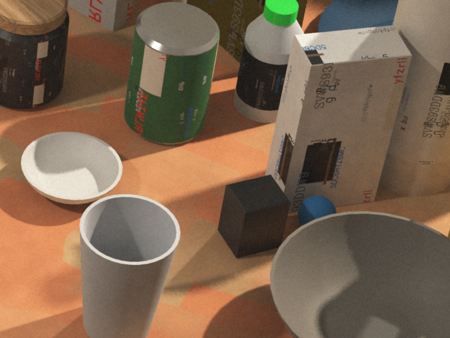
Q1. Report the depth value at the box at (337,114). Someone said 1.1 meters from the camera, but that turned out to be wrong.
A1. Approx. 1.52 meters.

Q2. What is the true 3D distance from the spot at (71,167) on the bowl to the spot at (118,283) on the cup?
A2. Approx. 0.23 meters.

